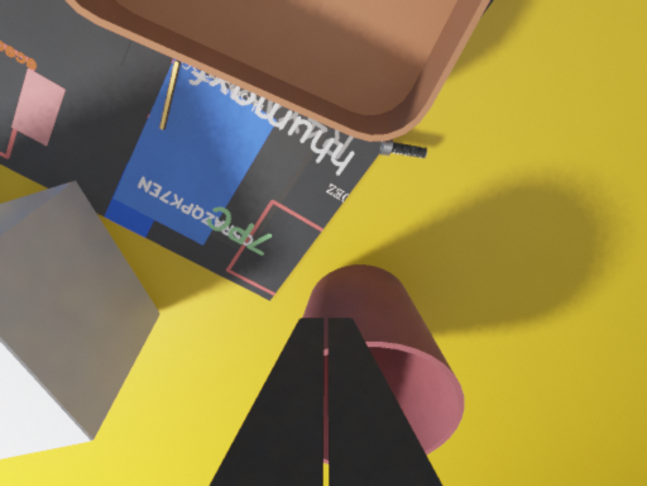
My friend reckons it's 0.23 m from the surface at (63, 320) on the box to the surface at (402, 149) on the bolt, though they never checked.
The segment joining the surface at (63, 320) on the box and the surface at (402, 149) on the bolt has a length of 0.181 m.
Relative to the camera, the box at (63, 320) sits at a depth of 0.199 m.
